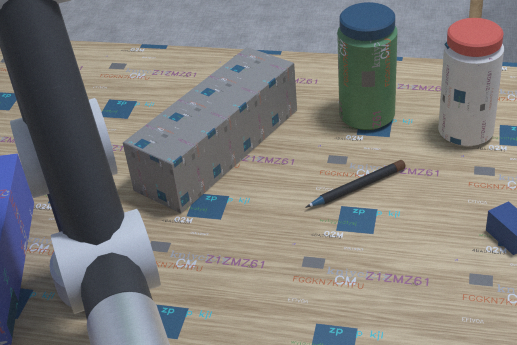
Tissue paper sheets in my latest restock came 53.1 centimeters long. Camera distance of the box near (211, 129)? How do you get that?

Physical span ≈ 22.7 cm
Edge pixels: (136, 191), (284, 59)
Span in the image = √((284 − 136)² + (191 − 59)²) = 198 px
Focal length ≈ 850 px
Distance = focal length × physical span / span in the image = 850 × 22.7 / 198 = 97.4 cm
